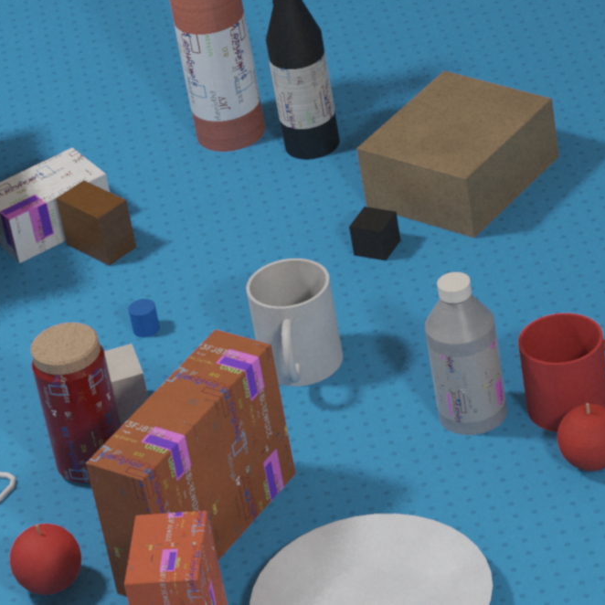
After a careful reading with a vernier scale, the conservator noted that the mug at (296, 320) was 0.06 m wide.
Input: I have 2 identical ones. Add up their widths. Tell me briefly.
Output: That comes to 0.12 m.
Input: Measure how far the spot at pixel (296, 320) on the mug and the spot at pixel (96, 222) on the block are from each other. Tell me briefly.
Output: Straight line: 0.25 m.
